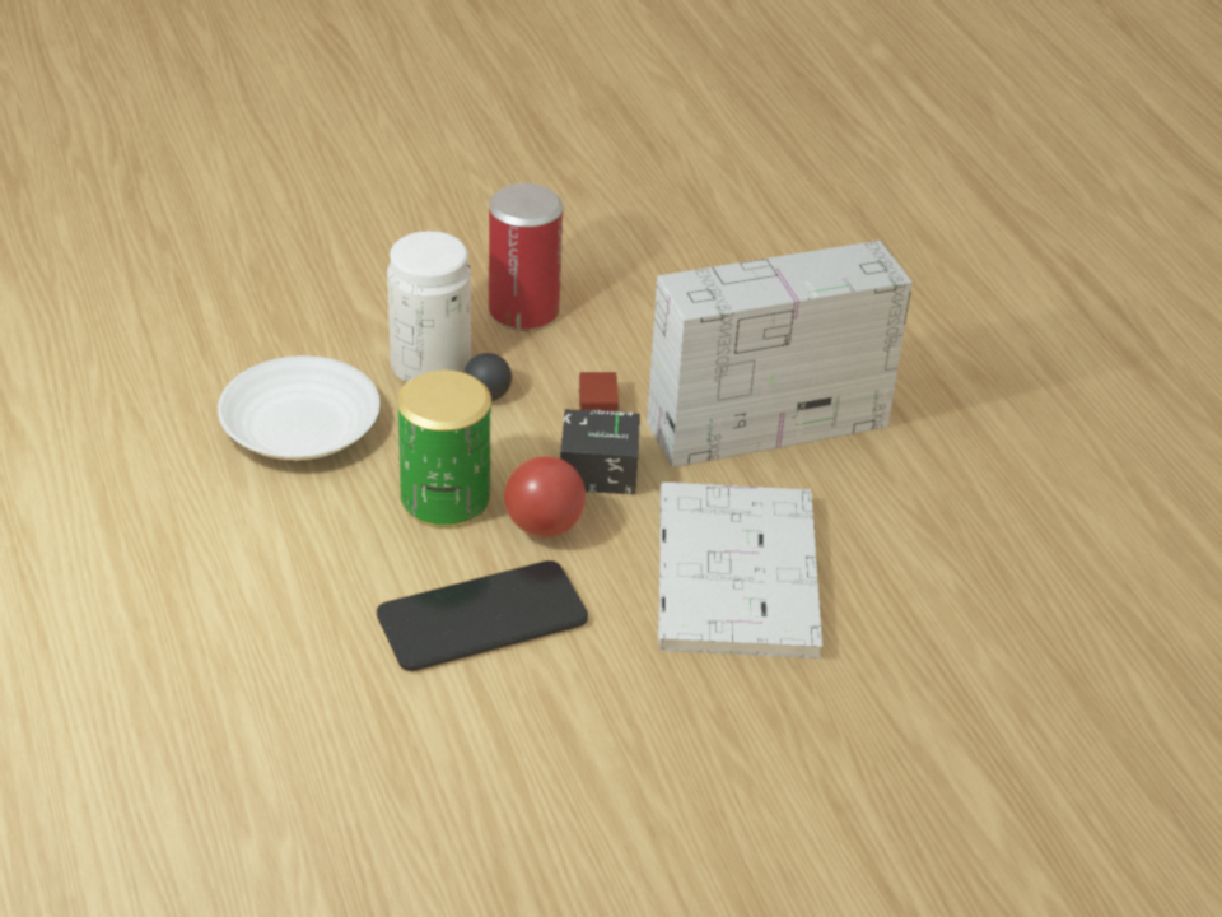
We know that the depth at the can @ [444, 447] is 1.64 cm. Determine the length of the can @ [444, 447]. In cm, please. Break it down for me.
1.64 cm can't be right, so I'll go by the picture.
Depth ≈ 163.9 cm
Opposite edges: (444, 371), (444, 525)
Span in the image = 525 − 371 = 154 px
Focal length ≈ 2040 px
Real span = depth × span in the image / focal length = 163.9 × 154 / 2040 = 12.4 cm
